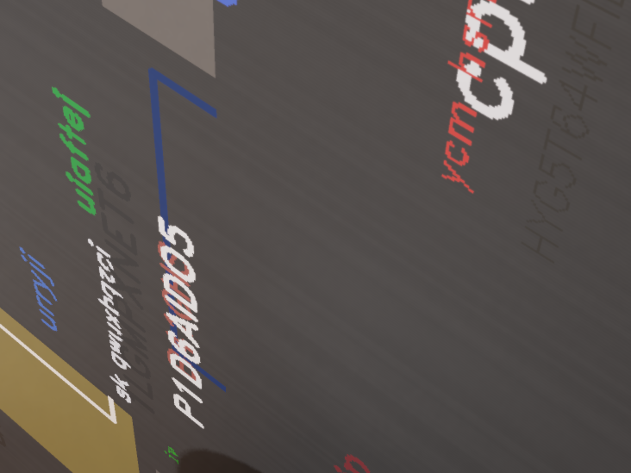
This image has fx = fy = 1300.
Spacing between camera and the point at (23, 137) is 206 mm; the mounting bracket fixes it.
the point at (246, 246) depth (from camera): 177 mm
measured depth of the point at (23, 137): 206 mm
